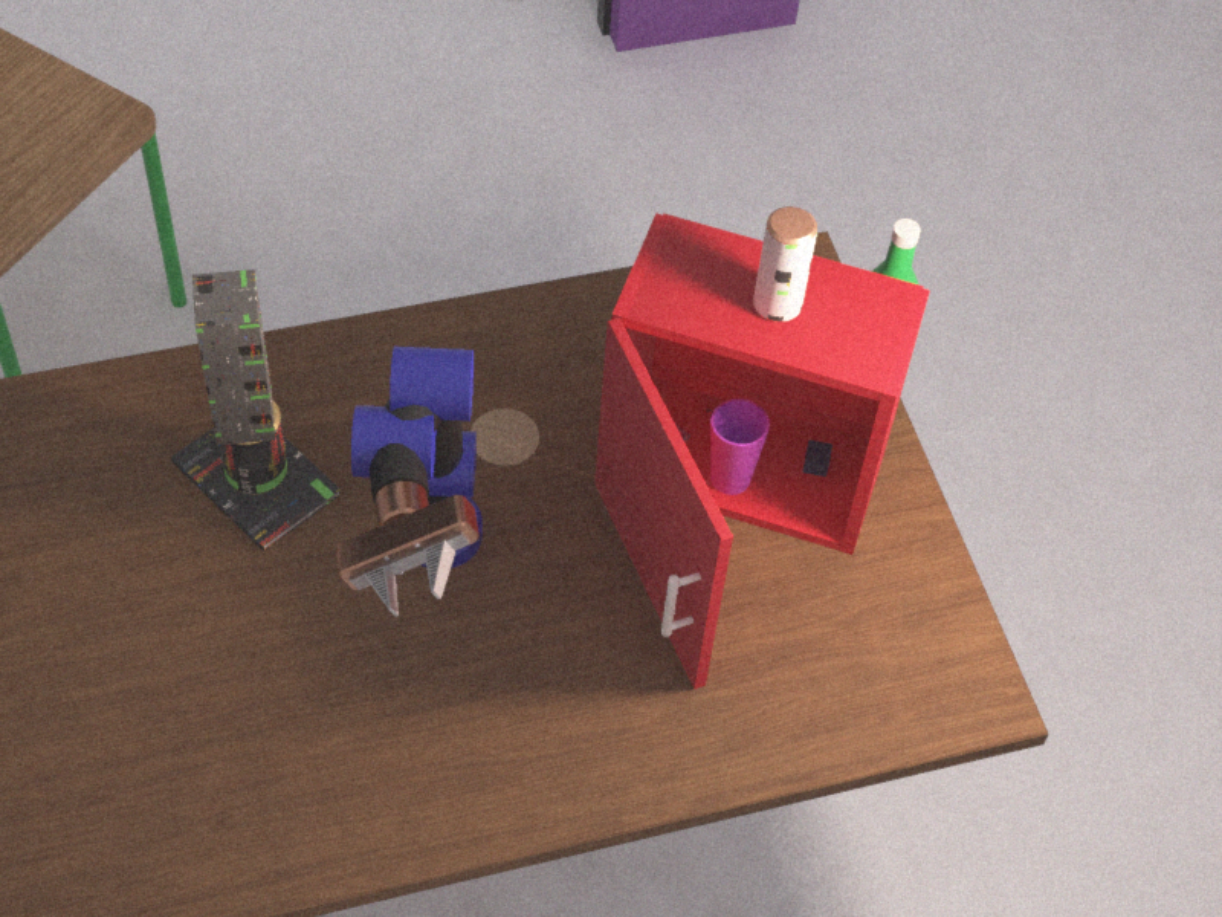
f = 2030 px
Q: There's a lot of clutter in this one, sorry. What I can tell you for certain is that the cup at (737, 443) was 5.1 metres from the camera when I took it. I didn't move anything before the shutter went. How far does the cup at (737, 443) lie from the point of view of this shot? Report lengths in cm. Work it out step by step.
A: Depth ≈ 510.0 cm, as given
So the depth is 510.0 cm.
